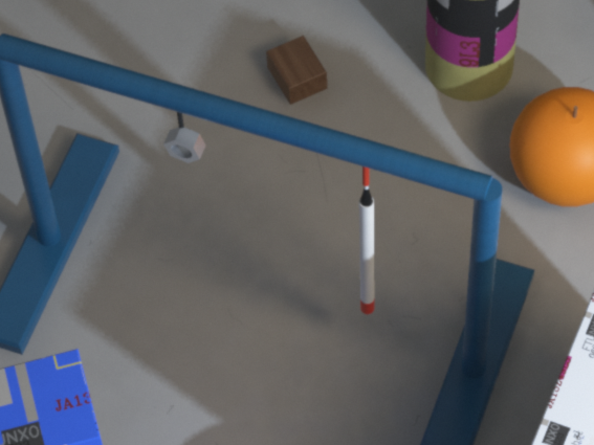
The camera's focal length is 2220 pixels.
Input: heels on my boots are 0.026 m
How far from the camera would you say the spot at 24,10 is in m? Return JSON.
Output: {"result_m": 1.54}
